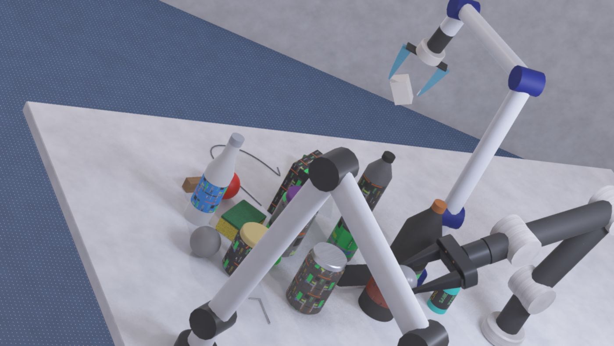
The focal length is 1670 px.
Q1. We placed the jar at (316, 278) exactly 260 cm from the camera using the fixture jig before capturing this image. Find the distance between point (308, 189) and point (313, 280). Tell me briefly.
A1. The 3D distance between point (308, 189) and point (313, 280) comes to 40 cm.

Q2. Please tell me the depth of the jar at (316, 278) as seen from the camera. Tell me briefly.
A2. The distance between the lens and the jar at (316, 278) is 260 cm.

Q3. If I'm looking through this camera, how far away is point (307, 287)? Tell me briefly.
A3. Point (307, 287) has a depth from the camera of 261 cm.

